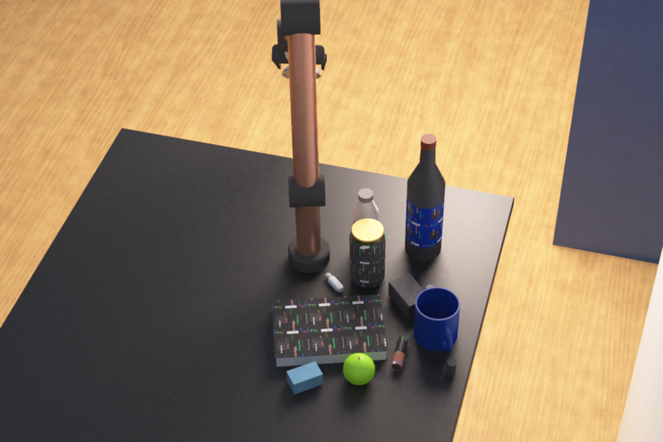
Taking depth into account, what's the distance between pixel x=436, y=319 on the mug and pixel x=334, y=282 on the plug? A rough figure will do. approximately 0.2 m
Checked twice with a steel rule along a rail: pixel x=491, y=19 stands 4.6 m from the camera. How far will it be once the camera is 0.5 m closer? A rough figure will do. 4.1 m
